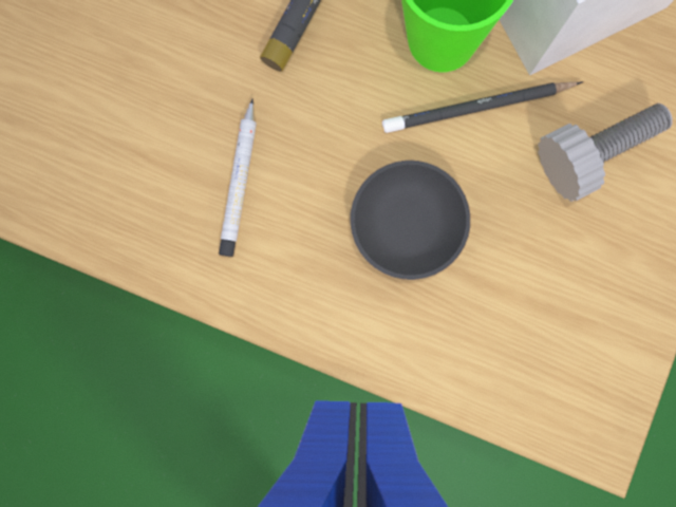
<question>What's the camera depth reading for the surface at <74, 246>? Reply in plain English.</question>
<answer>15.8 inches or so.</answer>
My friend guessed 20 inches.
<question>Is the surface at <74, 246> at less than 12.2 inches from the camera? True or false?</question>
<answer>False</answer>
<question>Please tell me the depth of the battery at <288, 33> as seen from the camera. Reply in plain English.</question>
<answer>Estimated at 15.2 inches.</answer>
